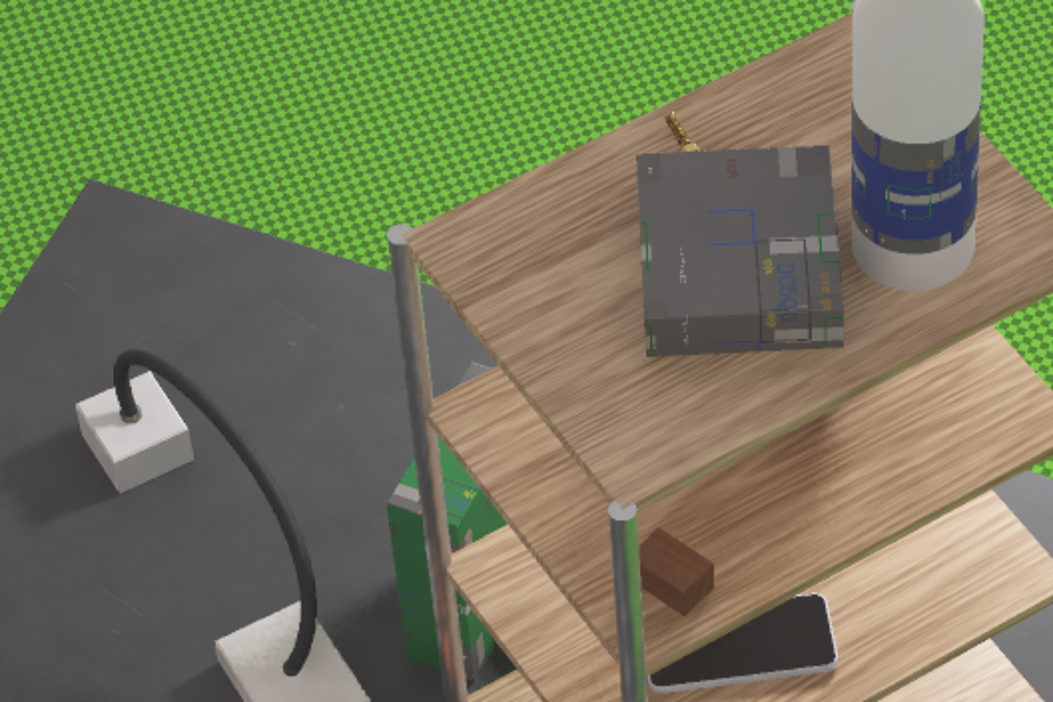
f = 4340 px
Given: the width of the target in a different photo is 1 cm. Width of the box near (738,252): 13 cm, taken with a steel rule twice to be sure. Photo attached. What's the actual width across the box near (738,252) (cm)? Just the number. 13
